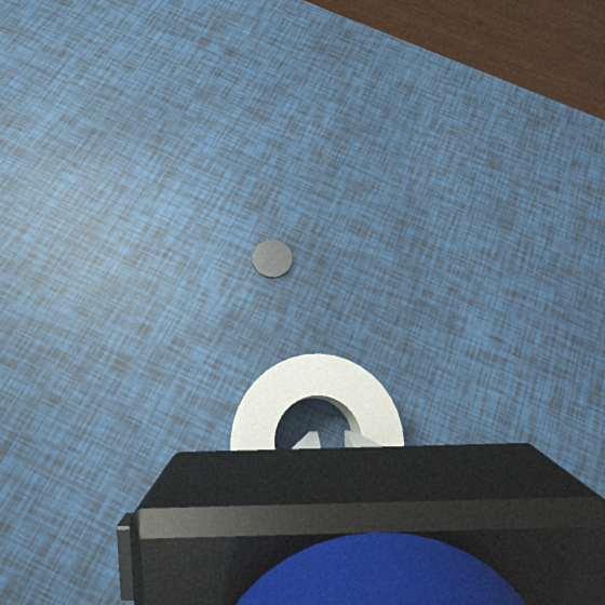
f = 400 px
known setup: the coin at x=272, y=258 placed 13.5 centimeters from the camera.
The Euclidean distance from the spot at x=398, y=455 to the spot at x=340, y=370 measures 5.5 centimeters.
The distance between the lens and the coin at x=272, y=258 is 13.5 centimeters.
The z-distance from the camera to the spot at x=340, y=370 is 11.3 centimeters.
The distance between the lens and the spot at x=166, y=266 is 13.3 centimeters.
